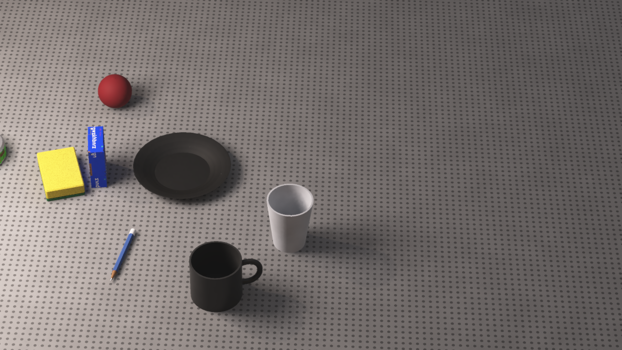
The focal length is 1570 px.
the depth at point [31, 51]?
3.22 metres

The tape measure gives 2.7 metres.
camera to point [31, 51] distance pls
2.7 metres

